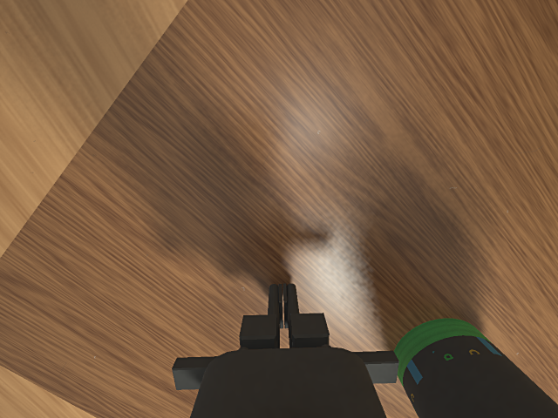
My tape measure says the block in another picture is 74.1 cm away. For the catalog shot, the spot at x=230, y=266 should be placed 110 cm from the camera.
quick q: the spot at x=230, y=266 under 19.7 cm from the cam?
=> Yep
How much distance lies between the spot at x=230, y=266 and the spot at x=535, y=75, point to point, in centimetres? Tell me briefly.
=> That's roughly 19.8 cm.
